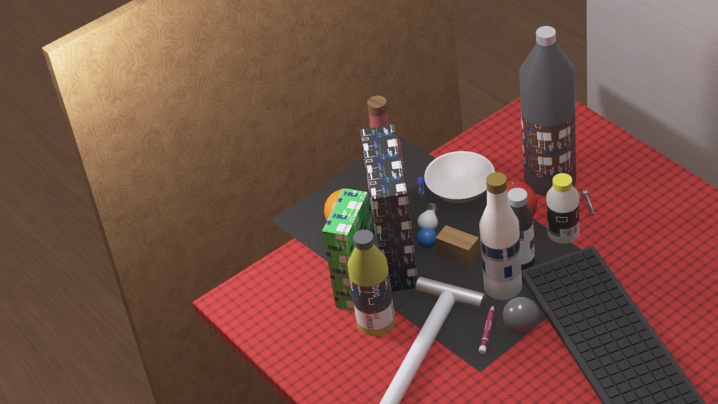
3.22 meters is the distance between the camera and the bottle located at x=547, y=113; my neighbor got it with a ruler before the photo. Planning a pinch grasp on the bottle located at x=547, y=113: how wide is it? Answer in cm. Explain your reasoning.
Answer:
Distance from the camera ≈ 322.0 cm (your figure)
Endpoints: (521, 111), (575, 110)
Size in pixels = √((575 − 521)² + (111 − 110)²) = 54 px
Focal length ≈ 1500 px
Actual size = distance from the camera × size in pixels / focal length = 322.0 × 54 / 1500 = 11.6 cm
